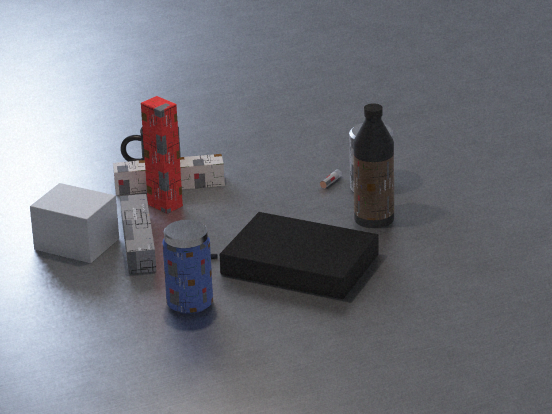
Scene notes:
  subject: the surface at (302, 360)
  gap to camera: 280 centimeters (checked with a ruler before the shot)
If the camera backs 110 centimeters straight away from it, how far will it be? 390 centimeters.
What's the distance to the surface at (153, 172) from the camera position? About 319 centimeters.
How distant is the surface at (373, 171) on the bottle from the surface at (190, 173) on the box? About 35 centimeters.
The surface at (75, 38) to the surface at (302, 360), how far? About 128 centimeters.
